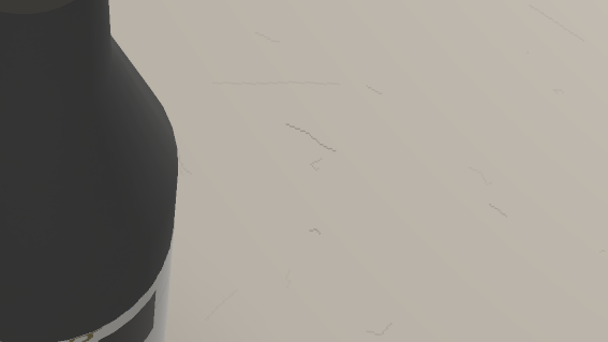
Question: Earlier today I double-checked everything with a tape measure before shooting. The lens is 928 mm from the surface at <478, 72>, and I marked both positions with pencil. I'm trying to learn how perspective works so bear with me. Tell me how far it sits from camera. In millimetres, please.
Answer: 928 millimeters.

